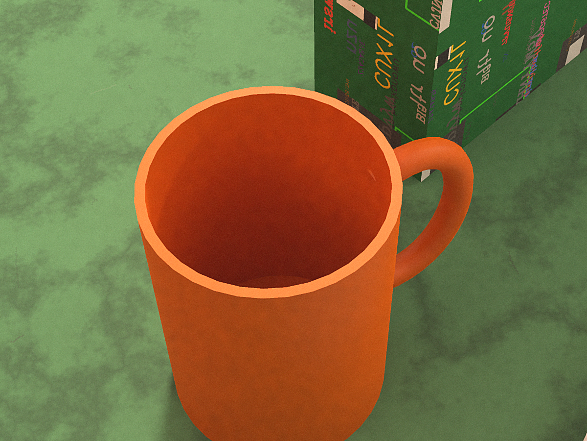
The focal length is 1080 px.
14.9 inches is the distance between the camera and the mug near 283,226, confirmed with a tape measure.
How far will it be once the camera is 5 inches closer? 9.9 inches
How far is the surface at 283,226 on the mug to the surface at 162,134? 3 inches
